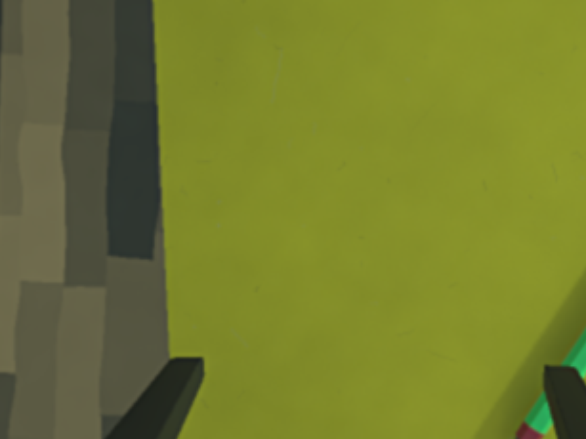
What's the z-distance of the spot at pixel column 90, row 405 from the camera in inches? The camera is separated from the spot at pixel column 90, row 405 by 11.7 inches.
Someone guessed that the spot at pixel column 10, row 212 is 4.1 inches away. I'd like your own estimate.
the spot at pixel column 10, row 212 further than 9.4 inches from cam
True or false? True.
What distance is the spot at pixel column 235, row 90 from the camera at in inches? Along the camera's viewing axis, the spot at pixel column 235, row 90 is 11.4 inches out.
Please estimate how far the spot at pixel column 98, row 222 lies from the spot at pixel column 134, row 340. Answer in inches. The vector from the spot at pixel column 98, row 222 to the spot at pixel column 134, row 340 has a length of 1.7 inches.
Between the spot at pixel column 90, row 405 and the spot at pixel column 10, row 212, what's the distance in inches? Measured in 3D, the distance from the spot at pixel column 90, row 405 to the spot at pixel column 10, row 212 is 2.9 inches.
